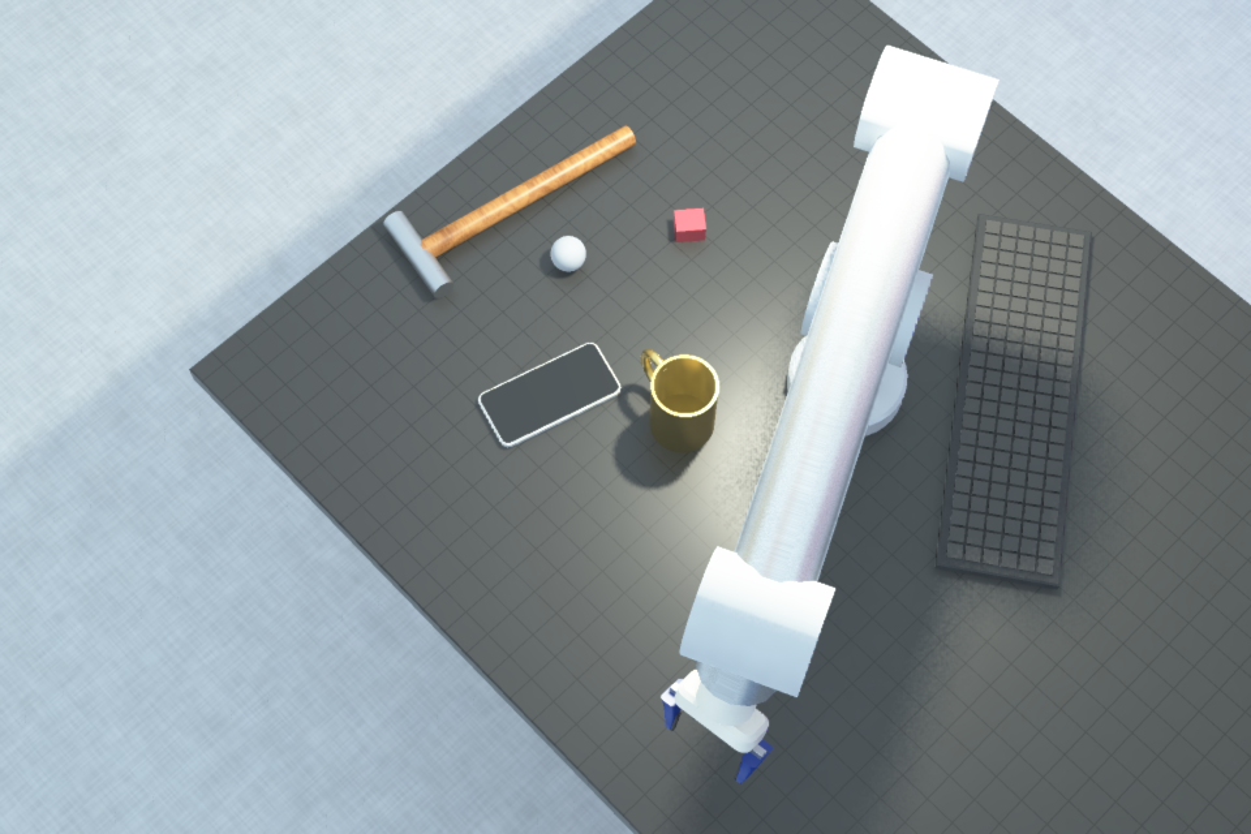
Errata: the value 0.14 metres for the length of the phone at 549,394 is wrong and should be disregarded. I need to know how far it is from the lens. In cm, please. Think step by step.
Physical span ~ 14.4 cm
Edge pixels: (489, 423), (607, 366)
Span in pixels = sqrt((607 - 489)**2 + (423 - 366)**2) = 131 px
Focal length ~ 1840 px
Distance = focal length * physical span / span in pixels = 1840 * 14.4 / 131 = 202.3 cm
